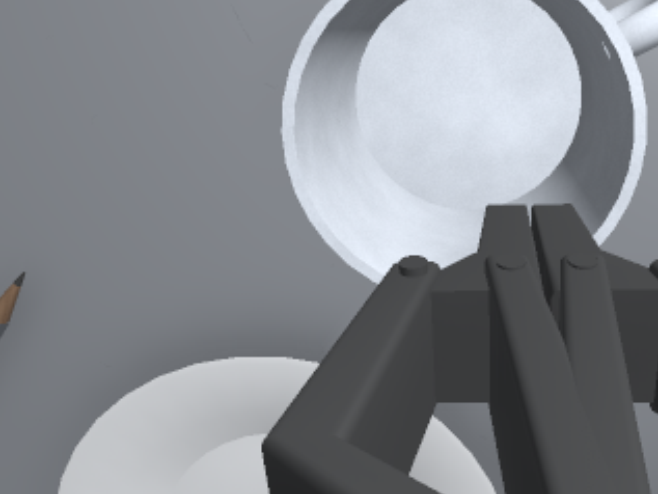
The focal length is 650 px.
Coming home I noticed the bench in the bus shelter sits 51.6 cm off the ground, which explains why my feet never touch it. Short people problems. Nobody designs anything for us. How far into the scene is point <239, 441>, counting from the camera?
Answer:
~29.4 cm.
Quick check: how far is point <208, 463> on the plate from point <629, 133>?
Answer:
~23.1 cm.
